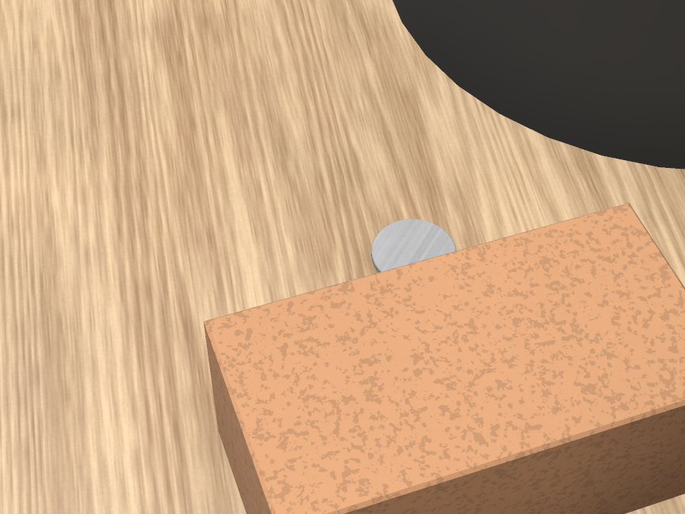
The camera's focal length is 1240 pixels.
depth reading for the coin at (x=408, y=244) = 0.34 metres
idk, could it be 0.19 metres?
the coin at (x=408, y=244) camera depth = 0.34 metres
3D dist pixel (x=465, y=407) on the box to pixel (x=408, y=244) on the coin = 0.09 metres
